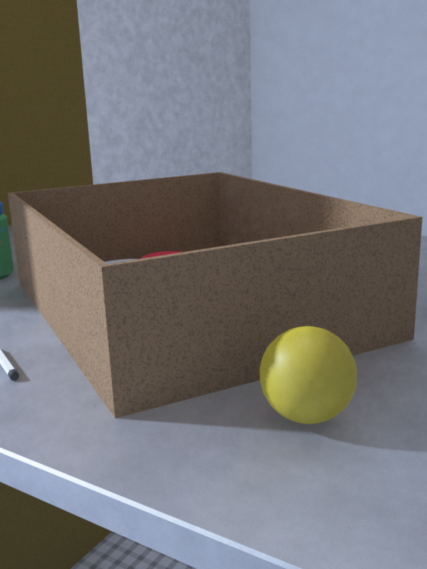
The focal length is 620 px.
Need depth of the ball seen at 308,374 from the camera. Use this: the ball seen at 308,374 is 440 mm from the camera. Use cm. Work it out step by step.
Depth = 44.0 cm (given)
So the depth is 44.0 cm.
